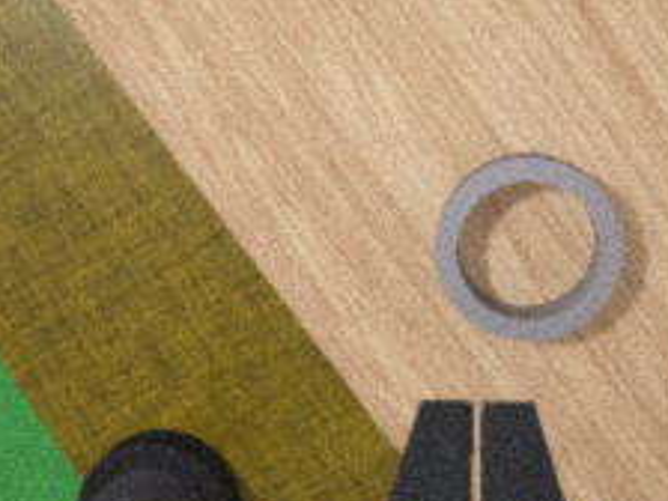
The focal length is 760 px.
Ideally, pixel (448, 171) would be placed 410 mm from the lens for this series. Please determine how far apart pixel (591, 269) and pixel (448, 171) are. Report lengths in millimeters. Around 95 mm.
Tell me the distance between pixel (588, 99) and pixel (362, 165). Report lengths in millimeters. Around 130 mm.
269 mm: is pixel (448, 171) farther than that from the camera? Yes.
